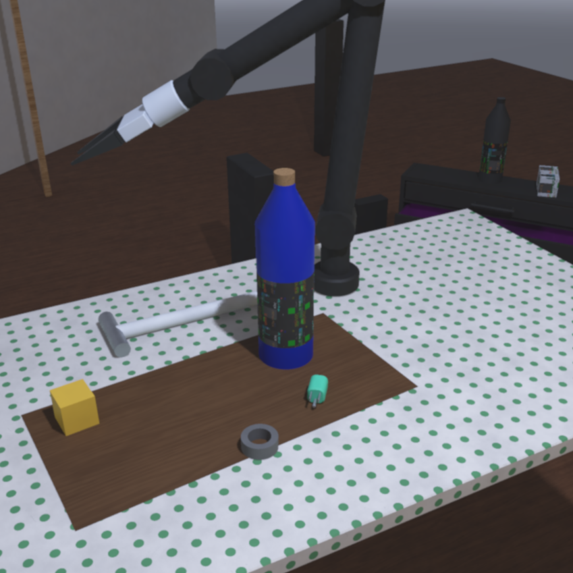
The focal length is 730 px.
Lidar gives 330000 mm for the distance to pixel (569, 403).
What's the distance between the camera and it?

That 330000 mm doesn't fit this picture. I'd estimate 1071 mm.

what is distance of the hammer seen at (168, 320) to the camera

Its depth is about 1241 mm.

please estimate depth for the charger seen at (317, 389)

That's 1058 mm.

